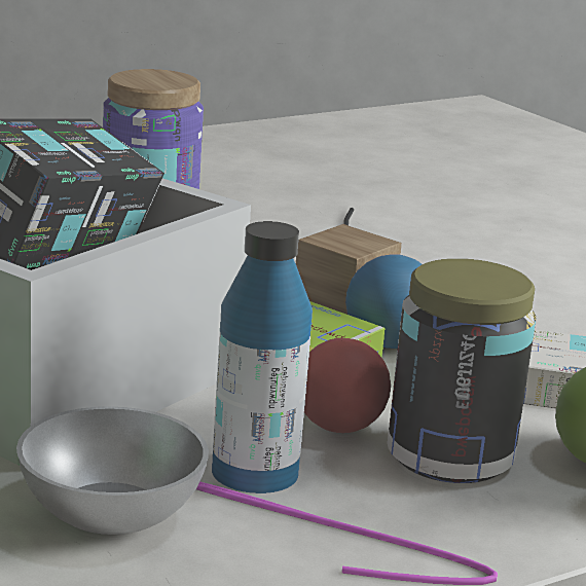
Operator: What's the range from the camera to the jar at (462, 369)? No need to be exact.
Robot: 88cm
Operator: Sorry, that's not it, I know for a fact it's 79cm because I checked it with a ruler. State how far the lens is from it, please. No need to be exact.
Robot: 79cm
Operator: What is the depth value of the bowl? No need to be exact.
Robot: 80cm
